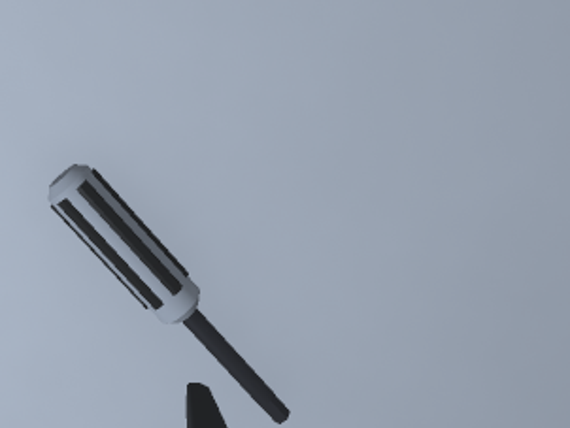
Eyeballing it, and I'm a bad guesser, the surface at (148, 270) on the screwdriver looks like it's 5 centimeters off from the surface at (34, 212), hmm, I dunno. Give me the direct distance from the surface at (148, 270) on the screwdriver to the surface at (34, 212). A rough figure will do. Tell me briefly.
4 centimeters or so.

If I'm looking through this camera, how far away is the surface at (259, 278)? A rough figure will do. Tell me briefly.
Somewhere near 25 centimeters.

